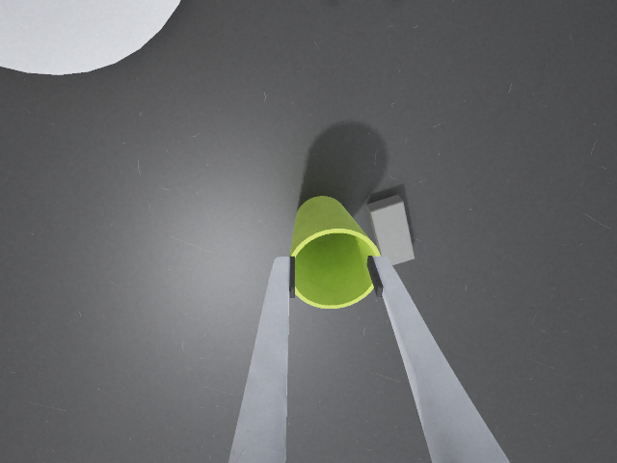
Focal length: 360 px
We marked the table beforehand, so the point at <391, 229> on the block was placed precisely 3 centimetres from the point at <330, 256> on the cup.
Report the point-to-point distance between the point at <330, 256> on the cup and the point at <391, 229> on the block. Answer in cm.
It comes to 3 centimetres.
